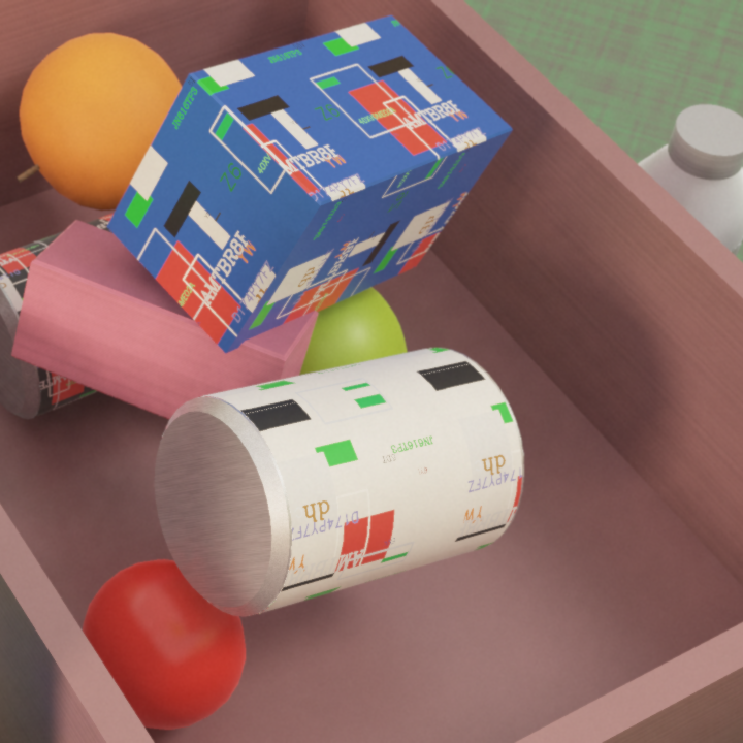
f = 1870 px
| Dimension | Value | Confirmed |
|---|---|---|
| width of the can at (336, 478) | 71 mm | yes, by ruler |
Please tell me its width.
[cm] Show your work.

Physical span = 7.1 cm (given)
No estimate is needed, so the answer is 7.1 cm.
